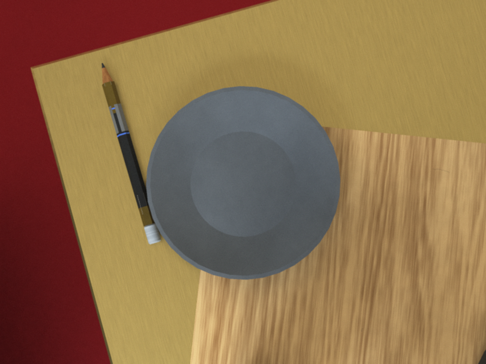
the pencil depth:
74.6 cm.
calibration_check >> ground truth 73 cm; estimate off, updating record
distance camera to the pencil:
73 cm.
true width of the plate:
14.1 cm.
